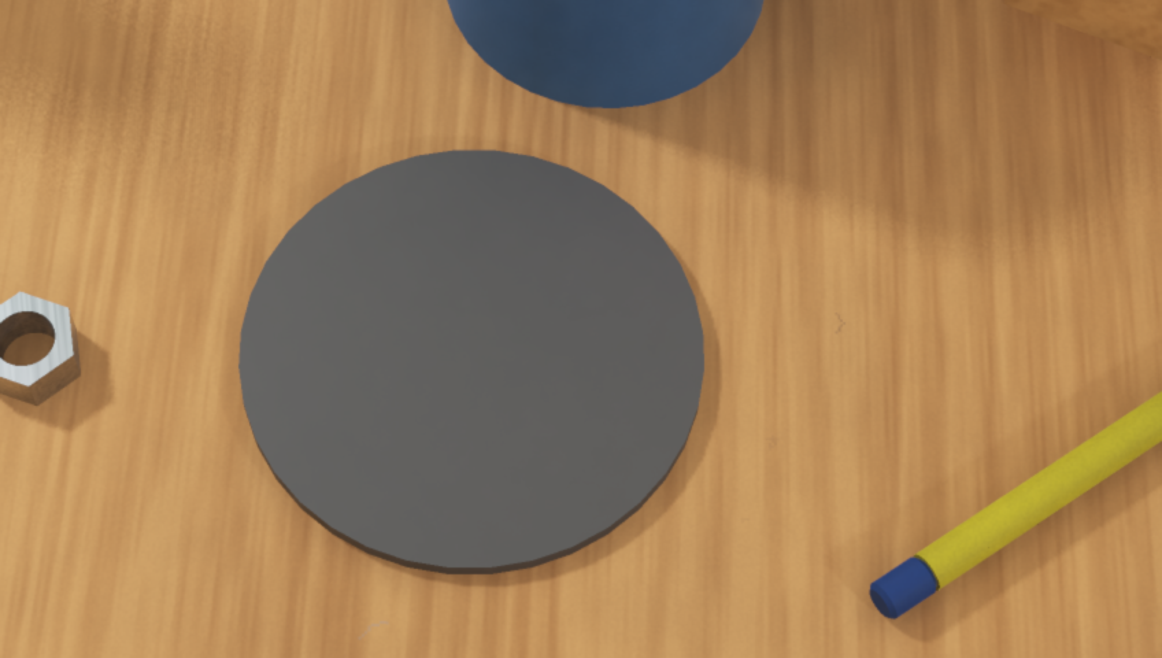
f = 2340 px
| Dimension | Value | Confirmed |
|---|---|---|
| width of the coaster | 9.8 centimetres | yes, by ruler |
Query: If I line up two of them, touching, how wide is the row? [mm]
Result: 196 millimetres.
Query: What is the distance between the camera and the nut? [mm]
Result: 484 millimetres.
